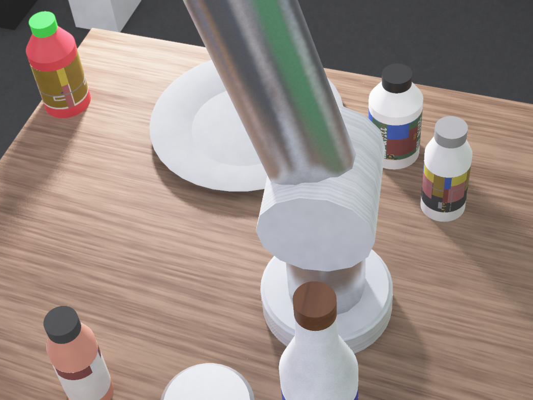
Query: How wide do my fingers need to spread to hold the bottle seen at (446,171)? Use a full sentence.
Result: Width-wise, the bottle seen at (446,171) comes in at 44 mm.
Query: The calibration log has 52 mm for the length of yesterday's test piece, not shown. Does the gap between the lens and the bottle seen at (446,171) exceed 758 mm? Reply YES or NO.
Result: YES
